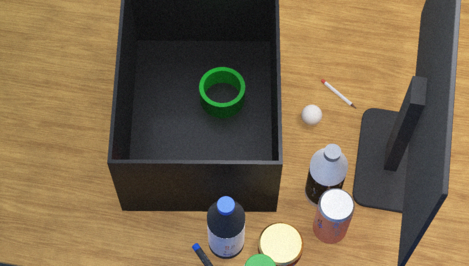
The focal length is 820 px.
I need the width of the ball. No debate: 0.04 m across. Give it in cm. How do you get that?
True size ≈ 4.0 cm (your figure)
So the width is 4.0 cm.
